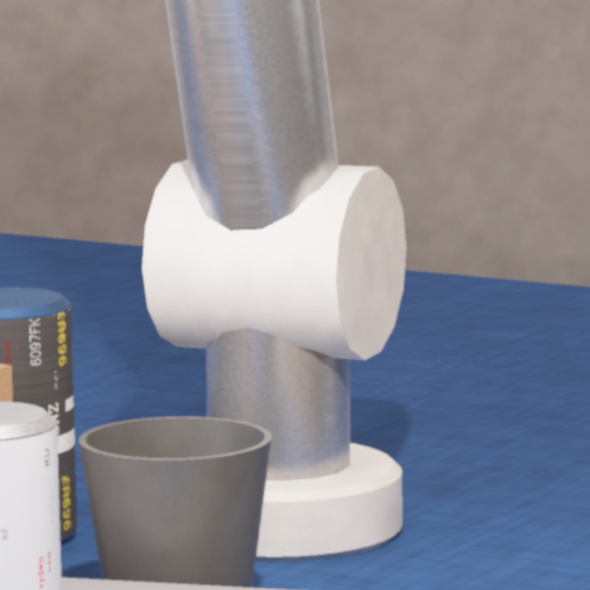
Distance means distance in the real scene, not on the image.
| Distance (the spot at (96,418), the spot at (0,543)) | 62.4 cm. |
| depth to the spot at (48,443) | 114.6 cm. |
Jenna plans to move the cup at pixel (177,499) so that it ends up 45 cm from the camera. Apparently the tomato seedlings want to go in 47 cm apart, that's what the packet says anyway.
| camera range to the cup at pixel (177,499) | 127.1 cm. |
